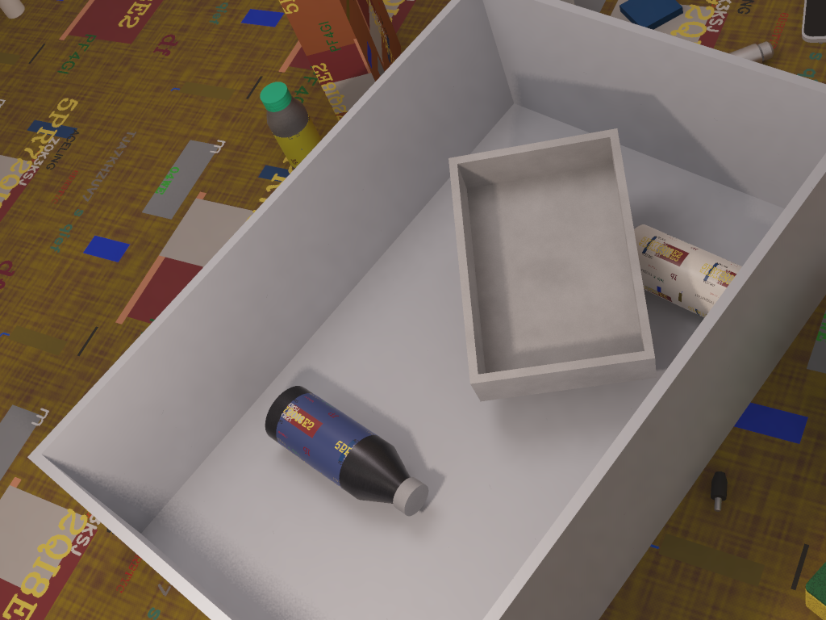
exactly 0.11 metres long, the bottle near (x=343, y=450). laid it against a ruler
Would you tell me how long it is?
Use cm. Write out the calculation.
Actual span ~ 11.0 cm (given)
Answer: 11.0 cm
